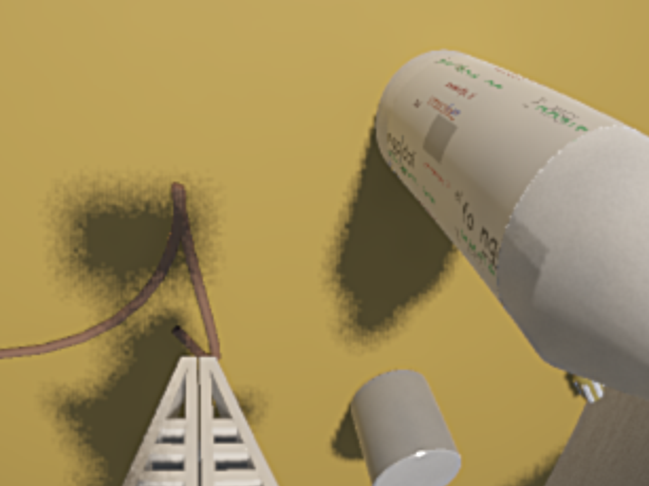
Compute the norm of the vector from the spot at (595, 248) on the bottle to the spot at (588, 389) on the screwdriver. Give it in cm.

My estimate is 27.8 centimetres.

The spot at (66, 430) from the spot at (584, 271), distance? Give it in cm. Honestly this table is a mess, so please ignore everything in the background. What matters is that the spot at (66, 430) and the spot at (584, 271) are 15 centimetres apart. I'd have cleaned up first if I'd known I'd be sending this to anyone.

15 centimetres, going by the figure you gave.

